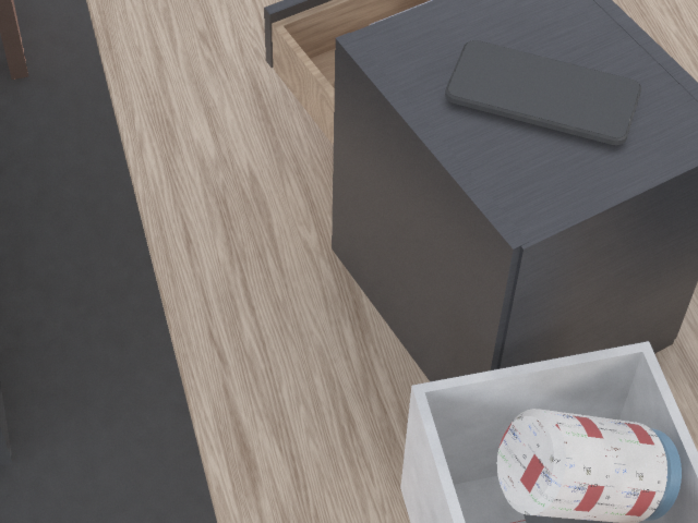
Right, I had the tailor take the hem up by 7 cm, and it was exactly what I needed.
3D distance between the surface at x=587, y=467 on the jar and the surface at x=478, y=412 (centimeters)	15.3
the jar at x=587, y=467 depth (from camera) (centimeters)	97.9
